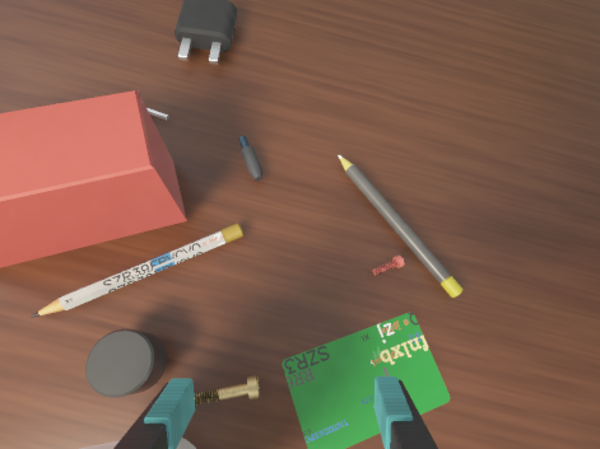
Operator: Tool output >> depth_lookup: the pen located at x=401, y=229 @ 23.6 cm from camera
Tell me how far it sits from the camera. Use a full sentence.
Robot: The pen located at x=401, y=229 sits 23.6 cm from the camera.
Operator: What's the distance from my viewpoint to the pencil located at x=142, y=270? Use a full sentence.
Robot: Seen from the camera, the pencil located at x=142, y=270 lies at a depth of 21.4 cm.
